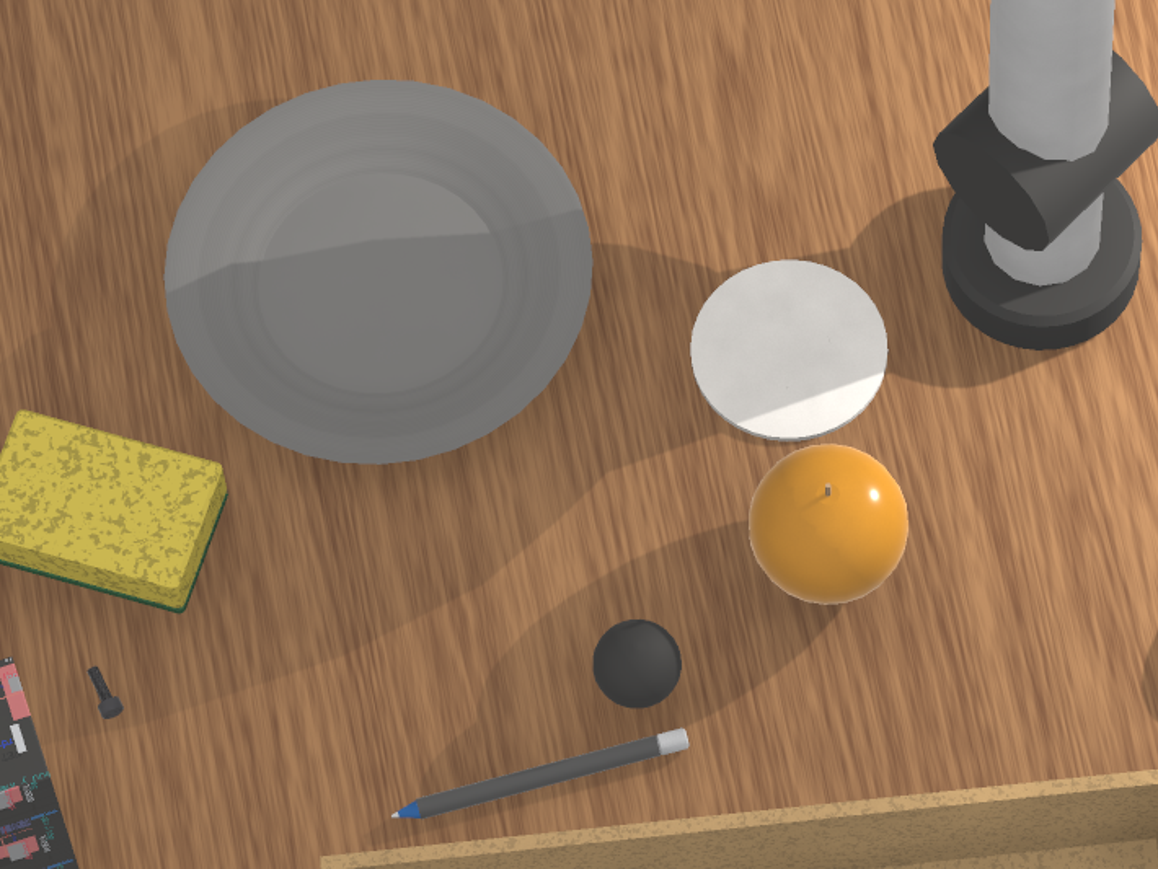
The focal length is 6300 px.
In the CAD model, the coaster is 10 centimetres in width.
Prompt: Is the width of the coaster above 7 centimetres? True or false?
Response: true

